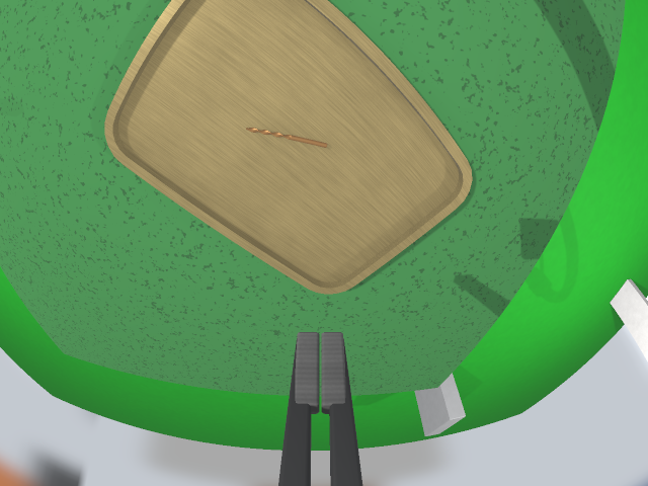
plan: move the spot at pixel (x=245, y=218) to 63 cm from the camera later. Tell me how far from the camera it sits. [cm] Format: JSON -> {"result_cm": 20.3}
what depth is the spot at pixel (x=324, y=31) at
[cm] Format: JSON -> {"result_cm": 12.9}
